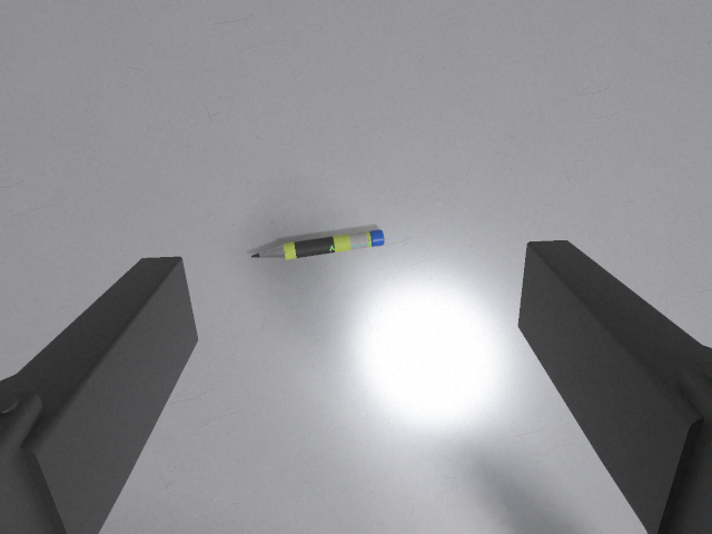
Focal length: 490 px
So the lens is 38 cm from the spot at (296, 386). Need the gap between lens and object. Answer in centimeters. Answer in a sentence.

The spot at (296, 386) is at a depth of 38 cm.

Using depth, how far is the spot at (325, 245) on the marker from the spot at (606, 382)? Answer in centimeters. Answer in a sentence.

The Euclidean distance from the spot at (325, 245) on the marker to the spot at (606, 382) measures 30 cm.

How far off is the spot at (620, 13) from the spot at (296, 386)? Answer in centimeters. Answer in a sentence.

The straight-line distance between the spot at (296, 386) and the spot at (620, 13) is 38 cm.

